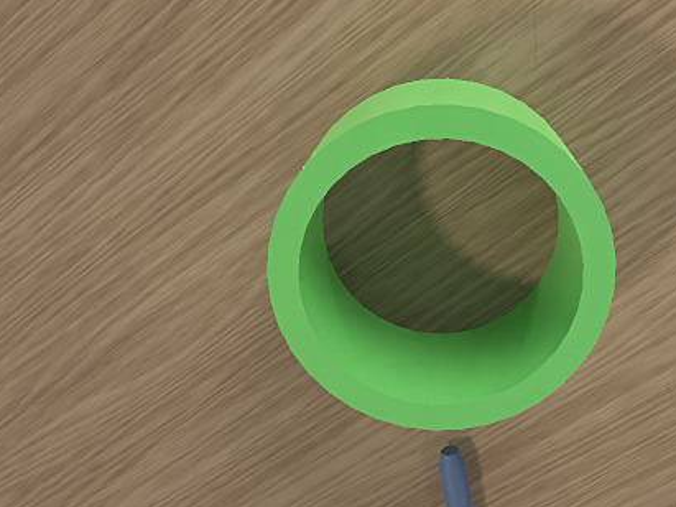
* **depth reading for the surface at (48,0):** 25 cm
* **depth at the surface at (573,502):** 29 cm
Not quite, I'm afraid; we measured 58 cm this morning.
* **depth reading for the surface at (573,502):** 58 cm
